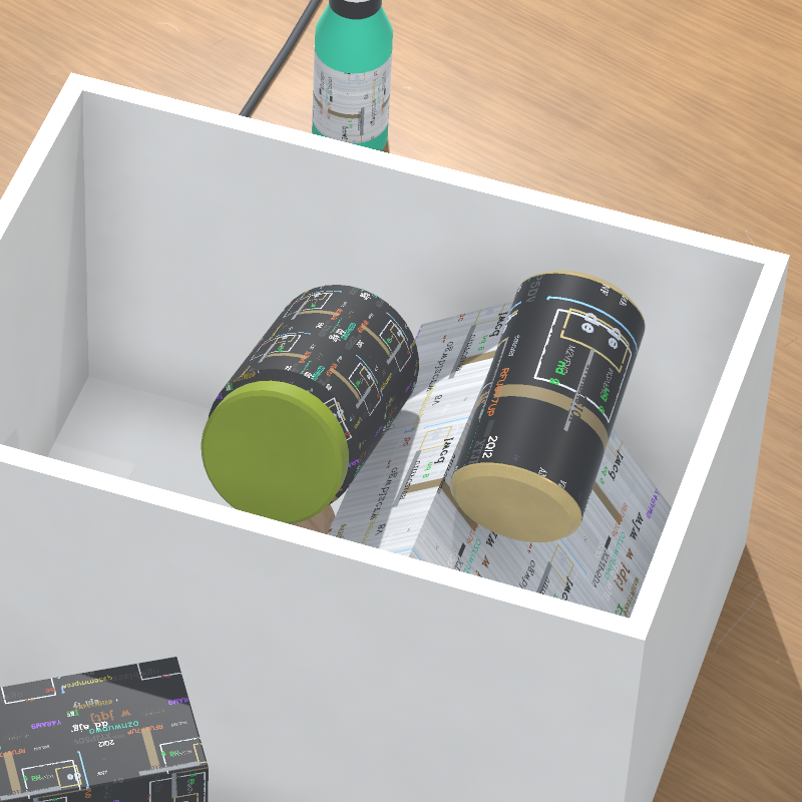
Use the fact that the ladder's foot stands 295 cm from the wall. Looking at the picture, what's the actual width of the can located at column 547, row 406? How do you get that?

Distance from the camera: about 207.8 cm
Edges: (484, 384), (612, 427)
Span in the image = sqrt((612 - 484)^2 + (427 - 384)^2) = 135 px
Focal length: about 4290 px
Real span = distance from the camera * span in the image / focal length = 207.8 * 135 / 4290 = 6.5 cm
